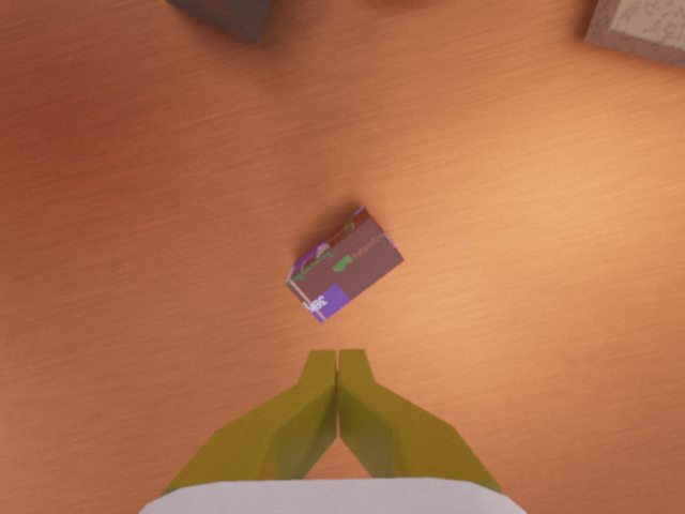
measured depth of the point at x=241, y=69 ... 0.24 meters
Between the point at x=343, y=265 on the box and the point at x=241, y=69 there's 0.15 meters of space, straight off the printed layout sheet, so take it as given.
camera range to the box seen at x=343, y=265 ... 0.23 meters
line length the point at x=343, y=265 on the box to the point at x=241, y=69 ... 0.15 meters
